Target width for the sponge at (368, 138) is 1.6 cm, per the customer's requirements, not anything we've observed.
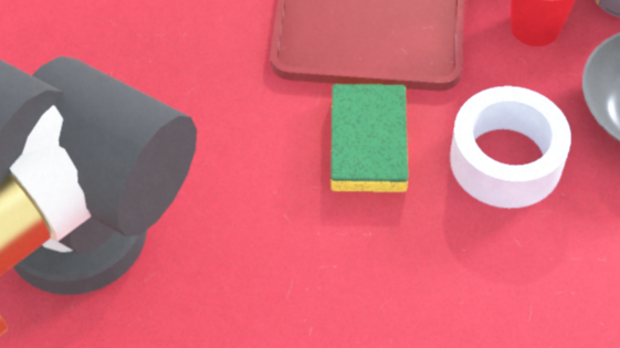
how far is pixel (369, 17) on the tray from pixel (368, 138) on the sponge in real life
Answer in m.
0.174
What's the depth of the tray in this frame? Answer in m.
1.256
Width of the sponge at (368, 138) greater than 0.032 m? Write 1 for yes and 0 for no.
1
